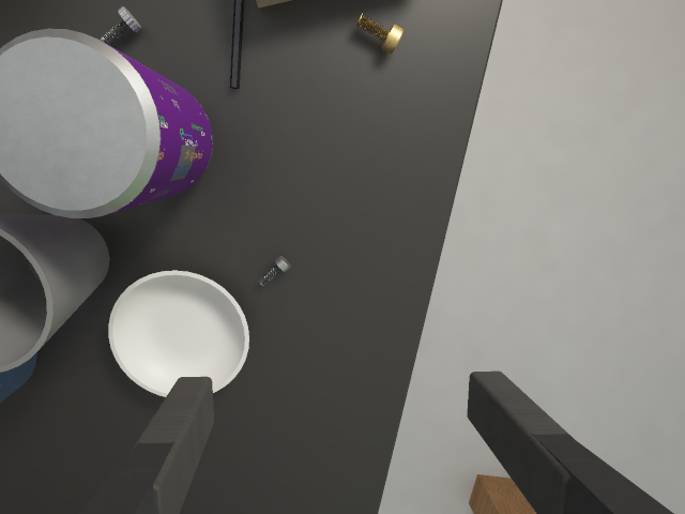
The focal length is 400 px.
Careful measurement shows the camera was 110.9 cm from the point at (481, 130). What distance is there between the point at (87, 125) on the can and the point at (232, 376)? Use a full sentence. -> In the real scene, the point at (87, 125) on the can and the point at (232, 376) are separated by 18.9 cm, point to point.
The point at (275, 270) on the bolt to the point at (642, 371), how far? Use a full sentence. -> The 3D distance between the point at (275, 270) on the bolt and the point at (642, 371) comes to 148.8 cm.
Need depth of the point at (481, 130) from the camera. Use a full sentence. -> The camera is separated from the point at (481, 130) by 110.9 cm.
